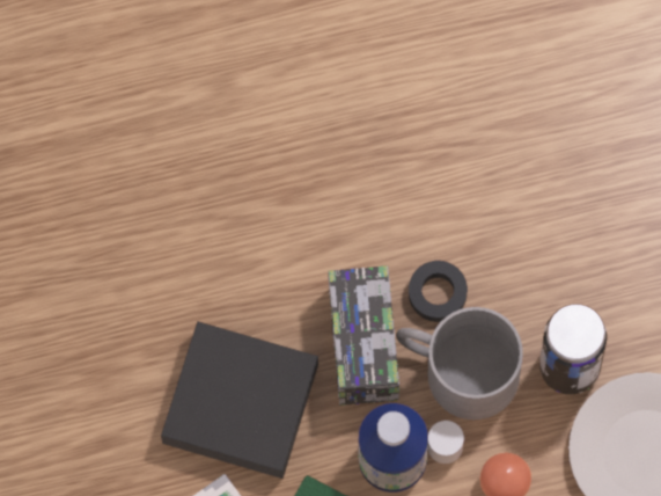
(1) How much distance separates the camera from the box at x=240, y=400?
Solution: 436 cm
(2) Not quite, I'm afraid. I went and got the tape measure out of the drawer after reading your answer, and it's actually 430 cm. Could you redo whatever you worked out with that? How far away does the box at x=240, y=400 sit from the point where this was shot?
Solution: 430 cm
